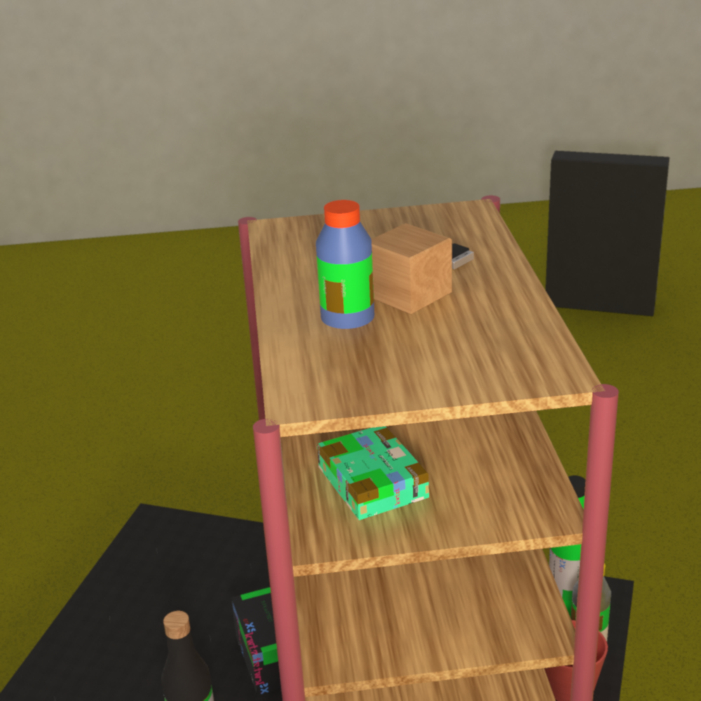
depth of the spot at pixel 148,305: 157.3 inches.
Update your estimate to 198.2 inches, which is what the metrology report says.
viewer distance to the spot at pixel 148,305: 198.2 inches.
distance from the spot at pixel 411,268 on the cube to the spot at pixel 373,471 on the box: 8.9 inches.
